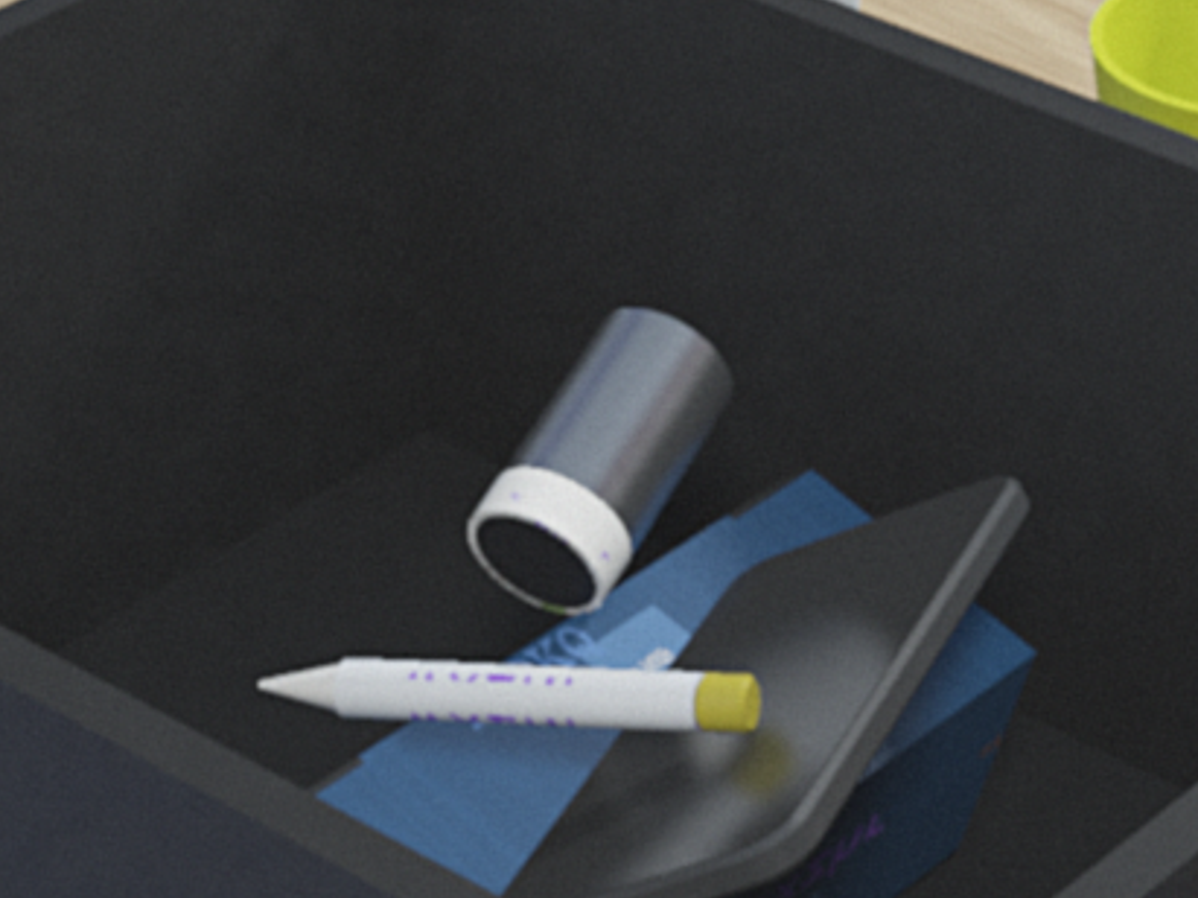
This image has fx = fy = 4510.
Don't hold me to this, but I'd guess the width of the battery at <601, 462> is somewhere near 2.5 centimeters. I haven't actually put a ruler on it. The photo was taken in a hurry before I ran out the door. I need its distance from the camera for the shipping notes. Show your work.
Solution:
True size ≈ 3.2 cm
Endpoints: (540, 421), (666, 501)
Apparent size = √((666 - 540)² + (501 - 421)²) = 149 px
Distance = focal length · true size / apparent size = 4510 · 3.2 / 149 = 96.9 cm
